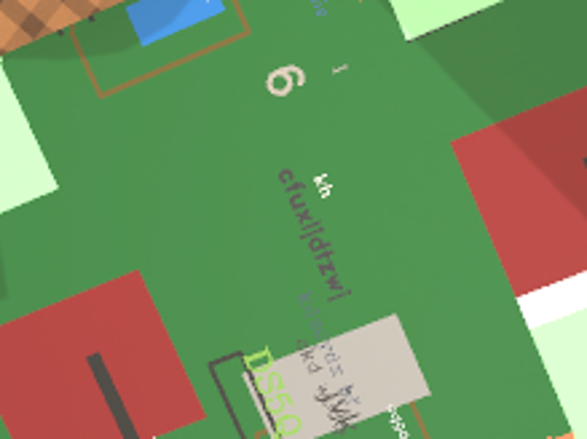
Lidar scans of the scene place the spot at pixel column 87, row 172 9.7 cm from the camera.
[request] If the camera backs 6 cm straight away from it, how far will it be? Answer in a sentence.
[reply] That comes to 15.7 cm.
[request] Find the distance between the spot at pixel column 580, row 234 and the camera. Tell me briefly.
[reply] 8.9 cm from the camera.
